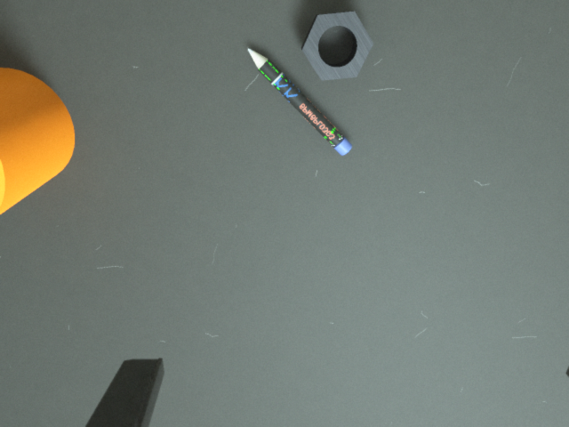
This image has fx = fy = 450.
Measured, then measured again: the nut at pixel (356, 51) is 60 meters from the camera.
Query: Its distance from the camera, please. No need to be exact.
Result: That 60 meters doesn't fit this picture. I'd estimate 0.28 meters.
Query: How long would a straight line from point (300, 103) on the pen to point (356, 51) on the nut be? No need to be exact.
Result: 0.05 meters.
